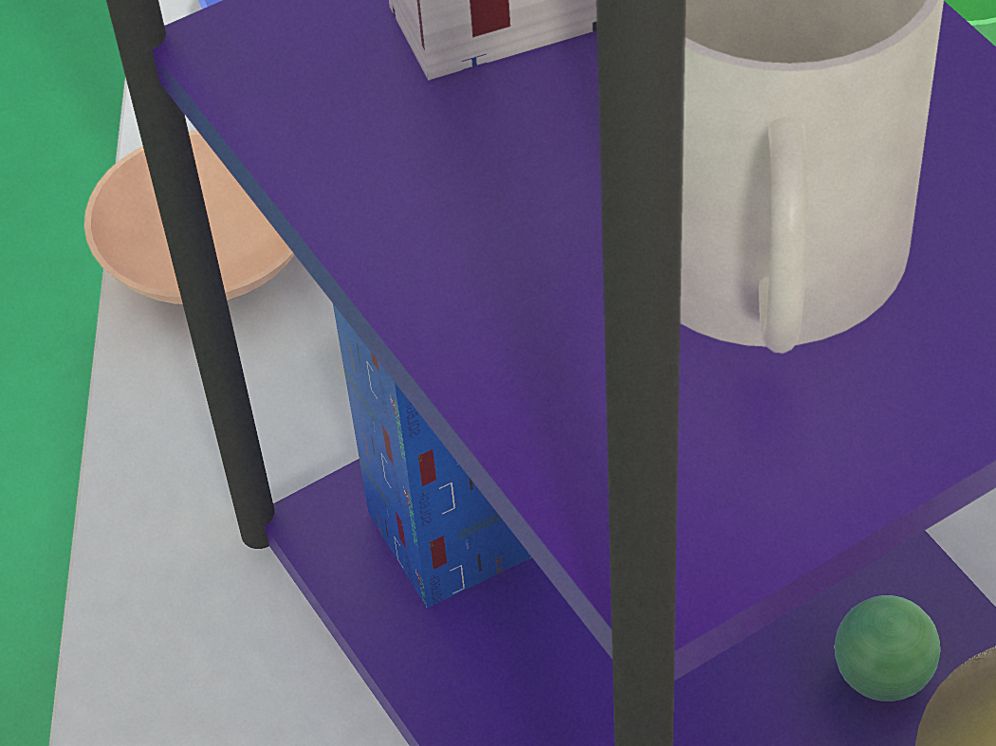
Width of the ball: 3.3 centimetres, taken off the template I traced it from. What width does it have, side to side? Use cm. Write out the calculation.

Physical span ≈ 3.3 cm (given)
So the width is 3.3 cm.
